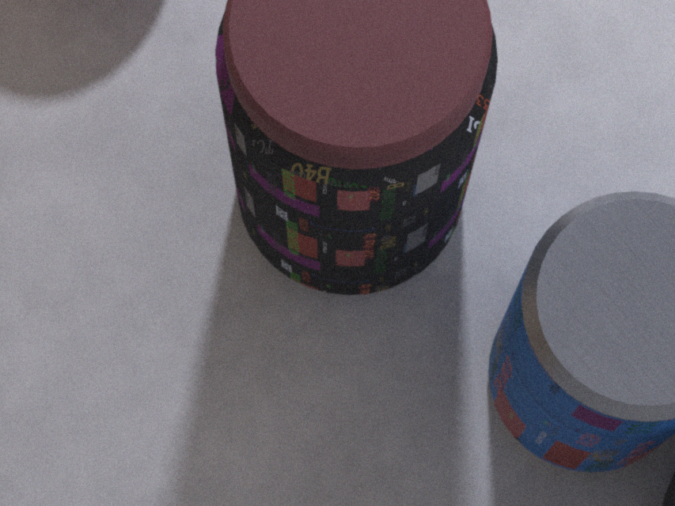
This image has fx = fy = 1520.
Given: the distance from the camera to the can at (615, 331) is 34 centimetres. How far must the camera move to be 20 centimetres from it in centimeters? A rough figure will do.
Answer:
14 centimetres
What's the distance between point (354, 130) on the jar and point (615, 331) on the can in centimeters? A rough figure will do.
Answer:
7 centimetres
